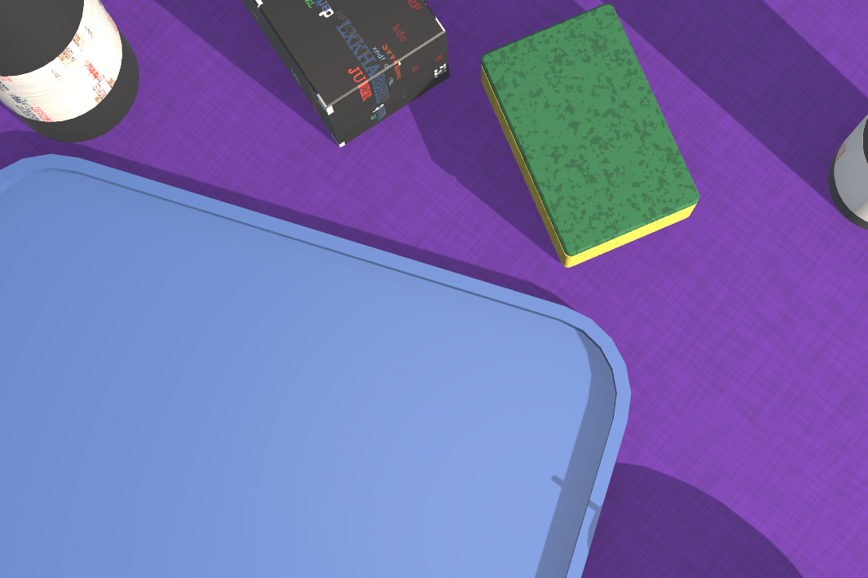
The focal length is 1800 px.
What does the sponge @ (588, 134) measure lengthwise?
3.9 inches
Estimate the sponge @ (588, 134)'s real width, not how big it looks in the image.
2.6 inches
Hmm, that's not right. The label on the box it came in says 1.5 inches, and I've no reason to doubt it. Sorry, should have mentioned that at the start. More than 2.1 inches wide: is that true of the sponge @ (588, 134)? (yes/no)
No
